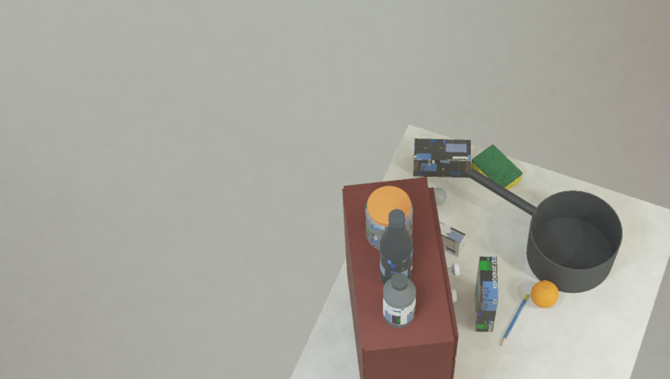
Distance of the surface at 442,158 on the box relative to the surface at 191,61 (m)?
1.39 metres
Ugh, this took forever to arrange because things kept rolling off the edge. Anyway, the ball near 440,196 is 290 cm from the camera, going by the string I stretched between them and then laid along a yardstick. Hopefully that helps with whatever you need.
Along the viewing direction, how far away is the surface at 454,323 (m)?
2.4 metres
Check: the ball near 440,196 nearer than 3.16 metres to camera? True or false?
True
